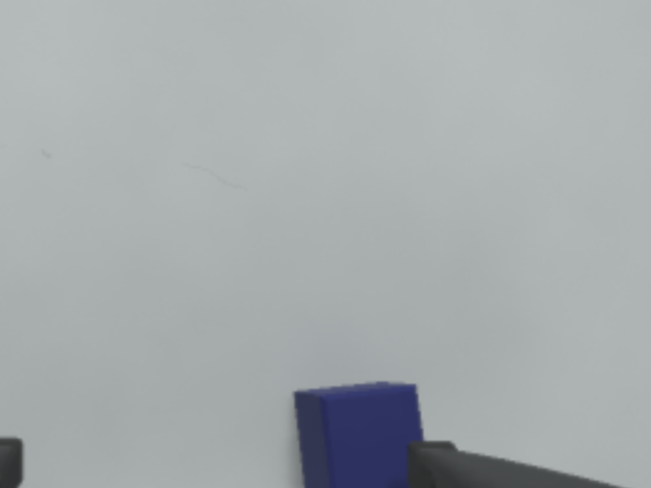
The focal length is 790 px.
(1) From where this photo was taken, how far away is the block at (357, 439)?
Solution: Approx. 153 mm.
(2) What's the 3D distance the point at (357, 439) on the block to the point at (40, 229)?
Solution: Approx. 75 mm.
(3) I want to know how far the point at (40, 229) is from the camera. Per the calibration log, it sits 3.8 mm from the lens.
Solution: I think there's been a mix-up: it looks like 158 mm, not 3.8 mm.
